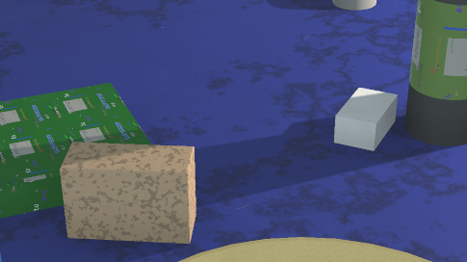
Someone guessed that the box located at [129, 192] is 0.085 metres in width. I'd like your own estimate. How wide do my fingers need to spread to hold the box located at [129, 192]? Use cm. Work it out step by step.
Depth ≈ 63.8 cm
Edges: (63, 190), (195, 195)
Apparent size = √((195 - 63)² + (195 - 190)²) = 132 px
Focal length ≈ 960 px
Real size = depth × apparent size / focal length = 63.8 × 132 / 960 = 8.8 cm
